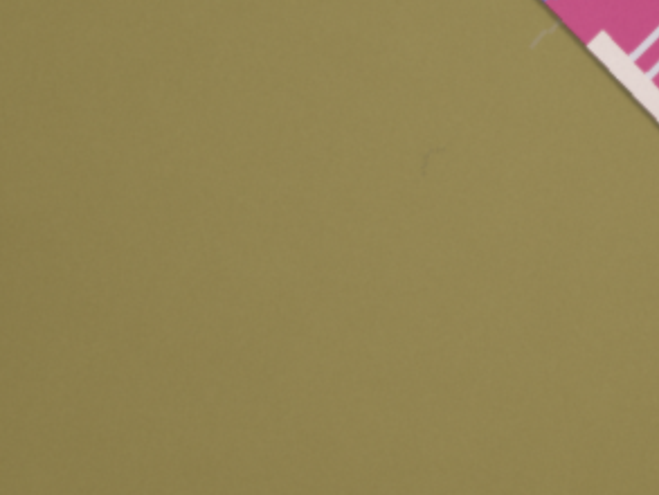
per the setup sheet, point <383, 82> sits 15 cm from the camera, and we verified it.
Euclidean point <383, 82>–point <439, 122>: 1 cm
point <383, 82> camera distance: 15 cm
